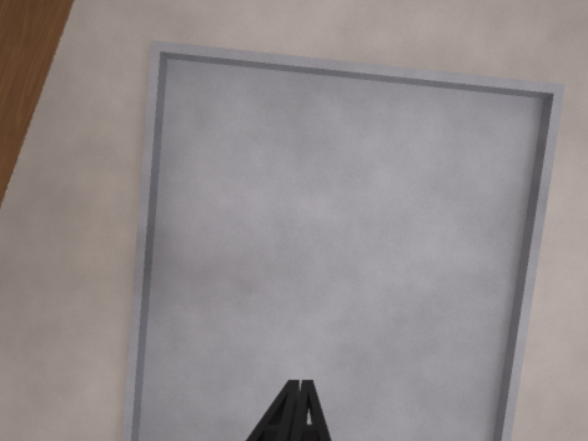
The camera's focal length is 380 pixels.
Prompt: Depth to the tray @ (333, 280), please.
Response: 18.6 centimeters

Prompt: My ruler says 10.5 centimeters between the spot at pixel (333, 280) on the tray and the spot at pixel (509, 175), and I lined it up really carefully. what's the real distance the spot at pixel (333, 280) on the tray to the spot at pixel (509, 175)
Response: 10.5 centimeters

